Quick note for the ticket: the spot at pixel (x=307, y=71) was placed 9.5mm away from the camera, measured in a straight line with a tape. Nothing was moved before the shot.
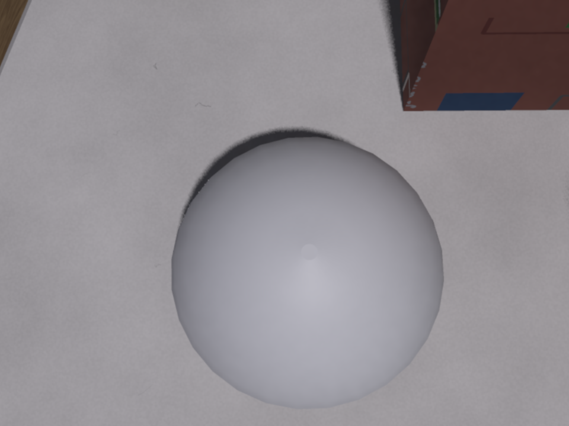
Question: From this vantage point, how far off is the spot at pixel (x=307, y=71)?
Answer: Roughly 260mm. The 9.5mm figure must have the wrong number or unit.

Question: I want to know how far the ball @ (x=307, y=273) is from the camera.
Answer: 182mm or so.

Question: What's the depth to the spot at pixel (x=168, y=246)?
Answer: Maybe 251mm.

